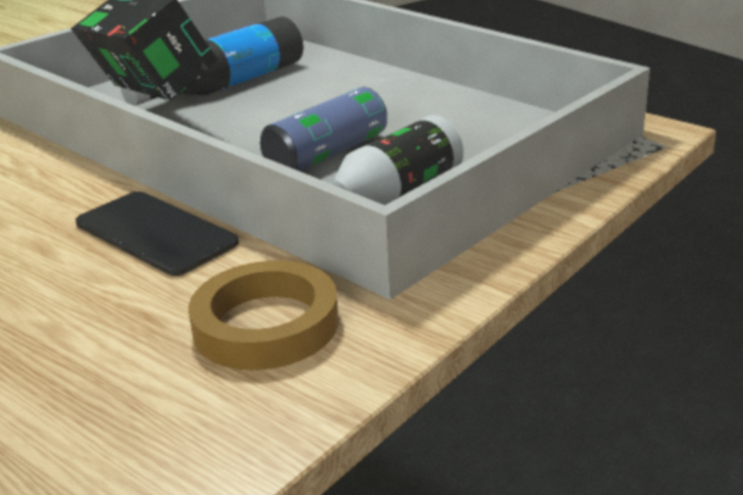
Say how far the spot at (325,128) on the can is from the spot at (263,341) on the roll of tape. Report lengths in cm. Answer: Approx. 31.9 cm
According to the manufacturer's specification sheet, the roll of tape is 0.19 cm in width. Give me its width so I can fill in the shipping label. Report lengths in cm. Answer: I think there's been a mix-up: it looks like 10.3 cm, not 0.19 cm.
